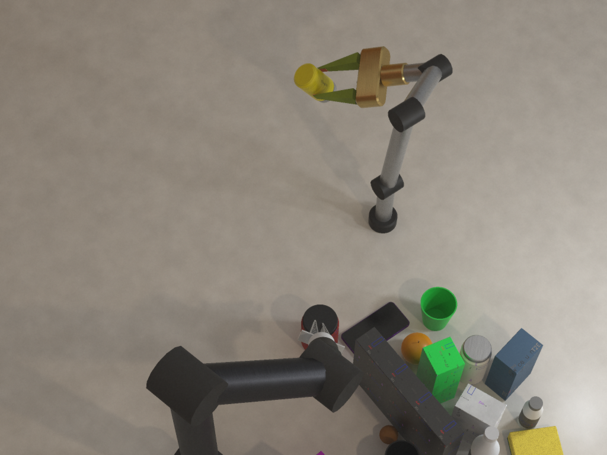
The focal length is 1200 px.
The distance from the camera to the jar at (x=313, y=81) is 2.84 m.
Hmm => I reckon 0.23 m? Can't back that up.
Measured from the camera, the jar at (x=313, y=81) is 2.84 m away.
